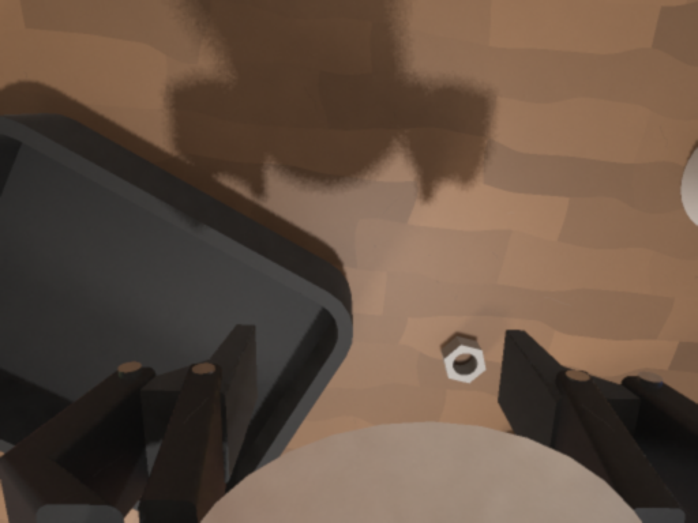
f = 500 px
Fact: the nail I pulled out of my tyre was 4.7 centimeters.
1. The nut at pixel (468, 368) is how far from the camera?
About 26 centimeters.
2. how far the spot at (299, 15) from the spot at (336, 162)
About 6.3 centimeters.
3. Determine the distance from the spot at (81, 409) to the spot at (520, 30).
About 21.5 centimeters.
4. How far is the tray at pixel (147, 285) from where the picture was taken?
About 24.6 centimeters.
